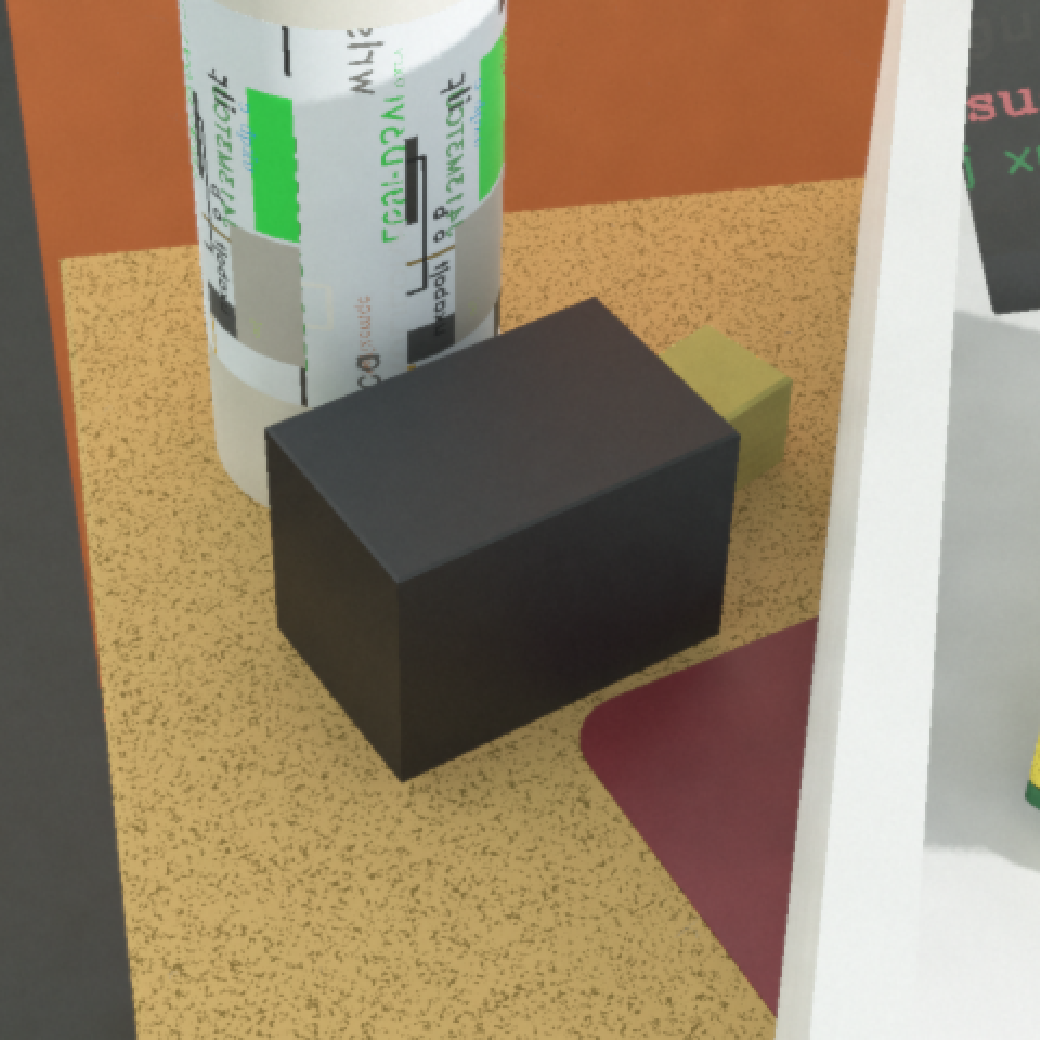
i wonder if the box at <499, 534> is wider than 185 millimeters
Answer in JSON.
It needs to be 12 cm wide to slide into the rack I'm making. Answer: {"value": false}
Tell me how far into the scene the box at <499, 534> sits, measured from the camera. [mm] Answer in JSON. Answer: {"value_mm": 563}
